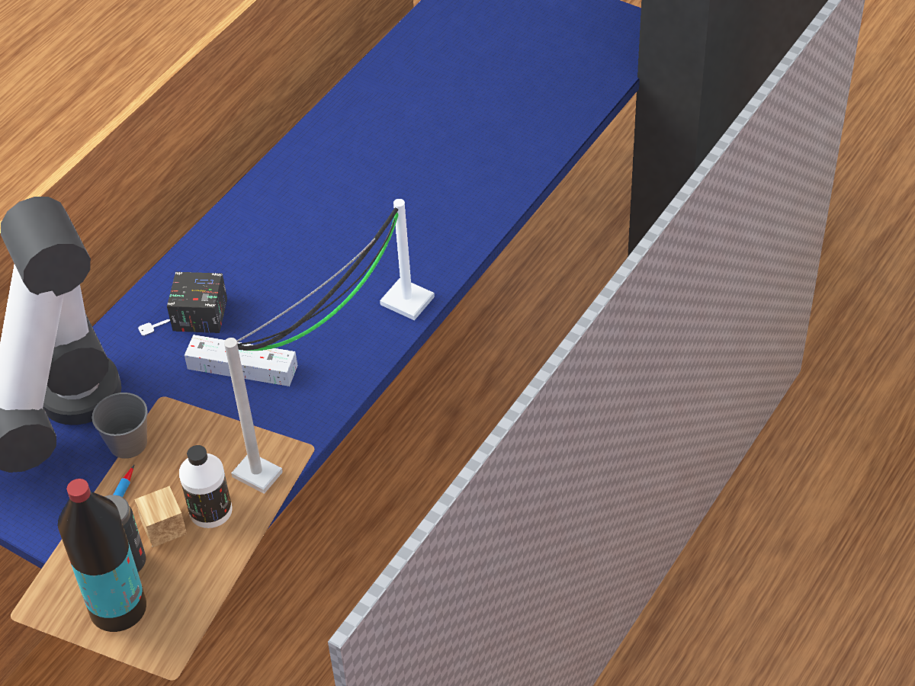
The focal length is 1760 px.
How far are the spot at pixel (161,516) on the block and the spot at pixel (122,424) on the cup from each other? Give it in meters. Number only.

0.24

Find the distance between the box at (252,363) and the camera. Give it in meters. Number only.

2.97

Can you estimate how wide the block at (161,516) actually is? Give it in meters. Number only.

0.06

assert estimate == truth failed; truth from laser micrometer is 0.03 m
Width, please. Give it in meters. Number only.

0.03

